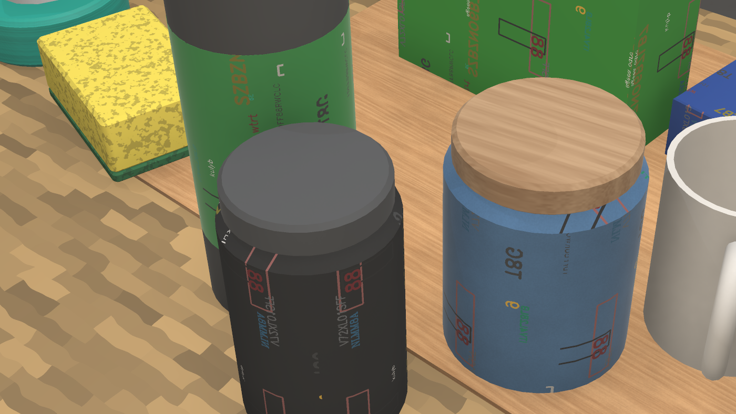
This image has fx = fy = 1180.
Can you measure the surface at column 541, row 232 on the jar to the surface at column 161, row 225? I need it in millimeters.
243 mm

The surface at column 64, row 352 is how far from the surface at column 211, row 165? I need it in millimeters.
123 mm

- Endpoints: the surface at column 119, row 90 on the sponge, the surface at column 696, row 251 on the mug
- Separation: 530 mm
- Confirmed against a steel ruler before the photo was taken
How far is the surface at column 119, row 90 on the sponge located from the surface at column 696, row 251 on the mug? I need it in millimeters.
530 mm

